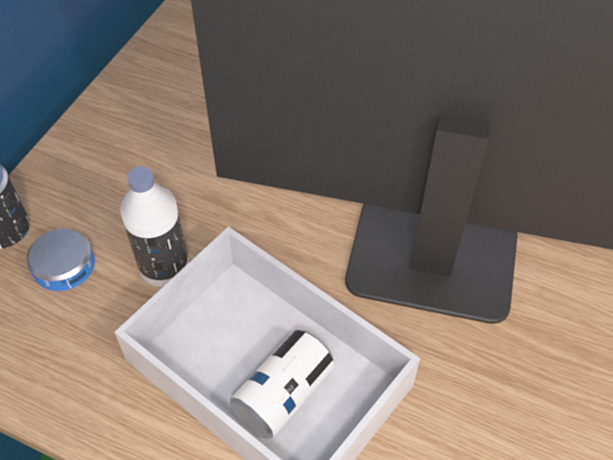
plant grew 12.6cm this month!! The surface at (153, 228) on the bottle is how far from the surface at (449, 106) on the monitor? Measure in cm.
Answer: around 37.7 centimeters
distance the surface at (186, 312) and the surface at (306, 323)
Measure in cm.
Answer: around 15.9 centimeters
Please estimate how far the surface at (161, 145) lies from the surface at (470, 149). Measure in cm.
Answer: around 53.6 centimeters
